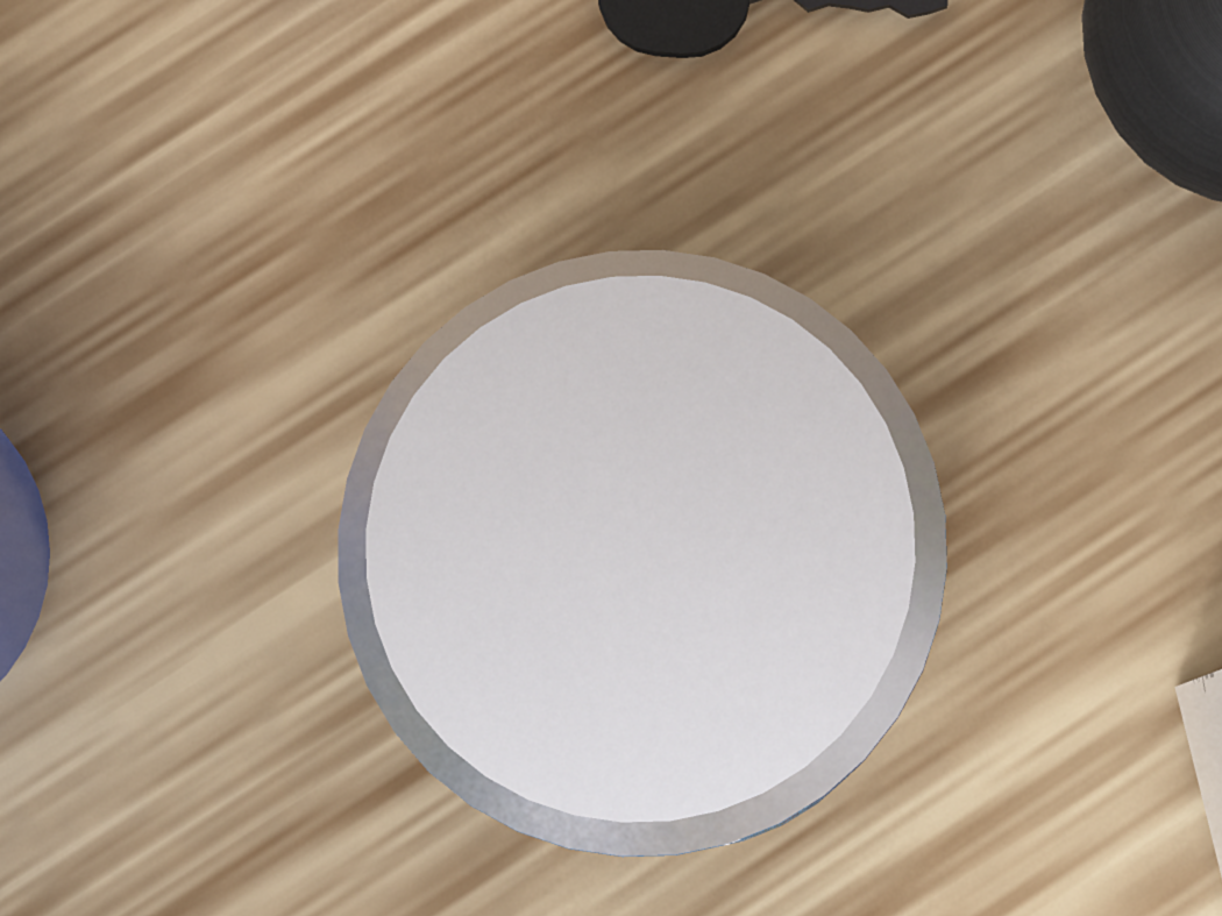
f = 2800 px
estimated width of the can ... 2.9 inches
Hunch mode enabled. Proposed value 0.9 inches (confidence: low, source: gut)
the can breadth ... 2.9 inches
